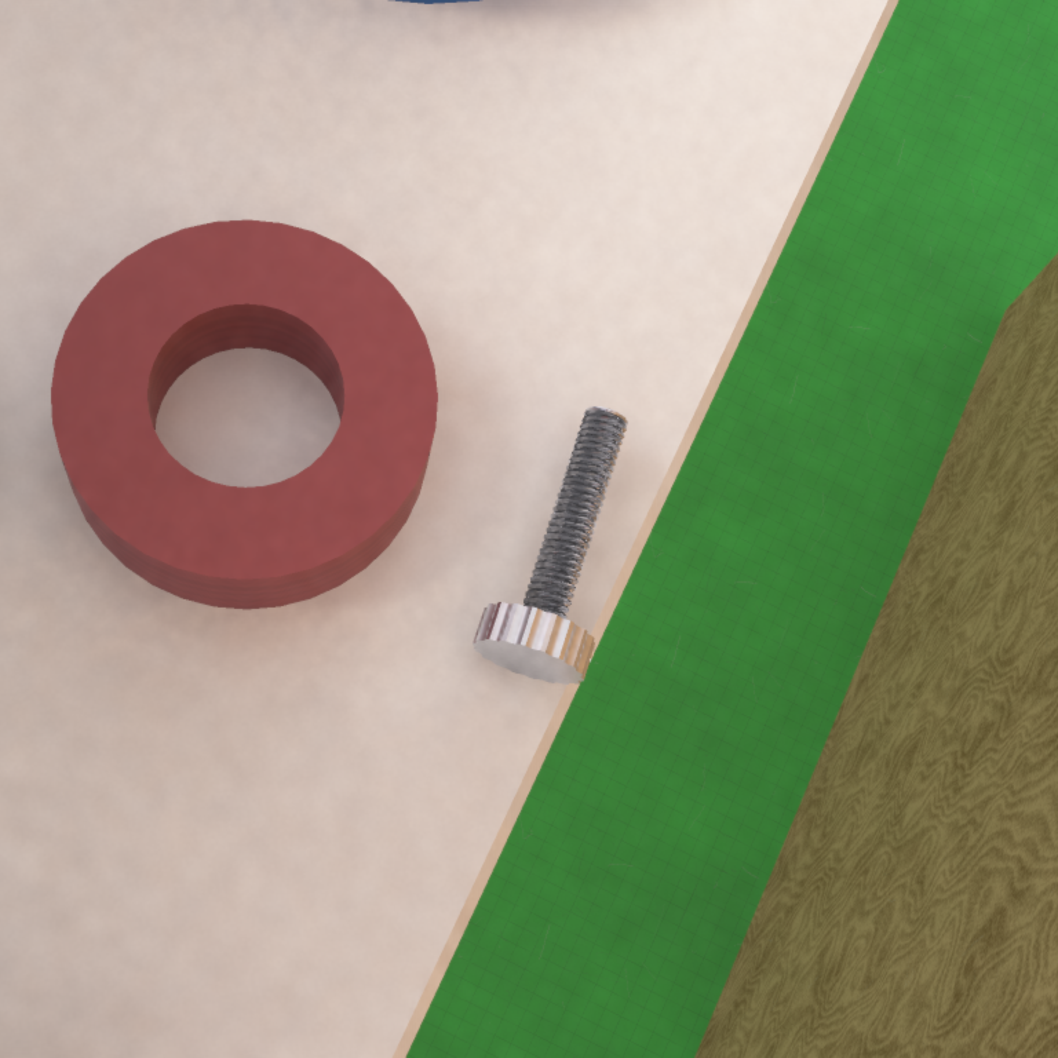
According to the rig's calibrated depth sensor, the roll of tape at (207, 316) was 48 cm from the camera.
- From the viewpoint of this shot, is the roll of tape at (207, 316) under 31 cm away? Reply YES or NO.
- NO
